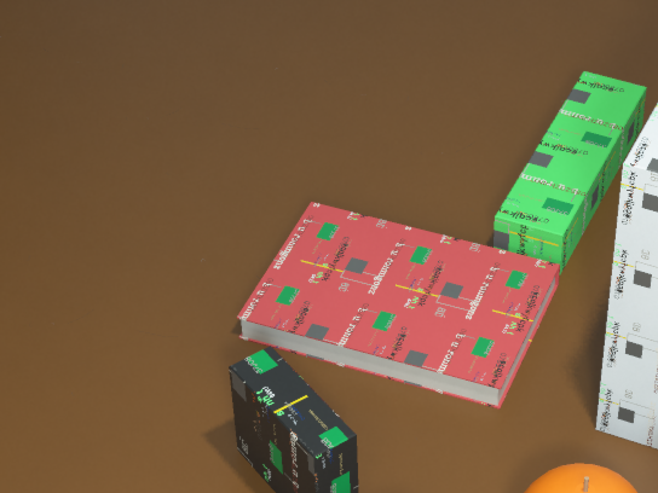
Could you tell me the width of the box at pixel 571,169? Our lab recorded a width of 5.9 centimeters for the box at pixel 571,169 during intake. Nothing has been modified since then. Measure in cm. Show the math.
Real span: about 5.9 cm (your figure)
Answer: 5.9 cm
